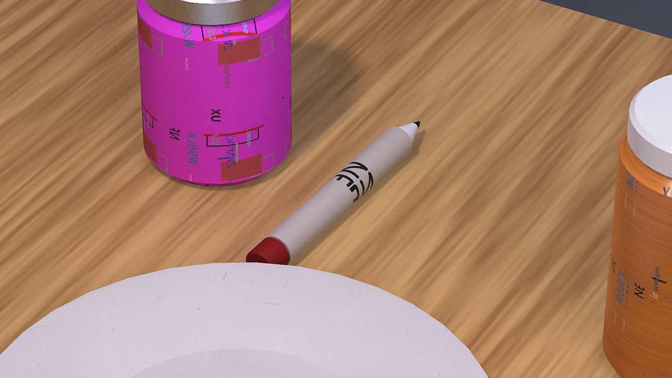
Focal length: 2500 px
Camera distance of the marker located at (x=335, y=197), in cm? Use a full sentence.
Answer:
The distance from the camera to the marker located at (x=335, y=197) is 113.5 centimeters.
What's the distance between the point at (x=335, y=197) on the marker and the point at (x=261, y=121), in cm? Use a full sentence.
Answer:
The direct distance between the point at (x=335, y=197) on the marker and the point at (x=261, y=121) works out to 4.9 centimeters.
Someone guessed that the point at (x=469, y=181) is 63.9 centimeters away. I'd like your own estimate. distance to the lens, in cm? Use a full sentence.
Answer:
In camera coordinates, the point at (x=469, y=181) has a depth of 117 centimeters.
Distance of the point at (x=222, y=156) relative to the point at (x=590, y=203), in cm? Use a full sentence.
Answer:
The segment joining the point at (x=590, y=203) and the point at (x=222, y=156) has a length of 17.1 centimeters.
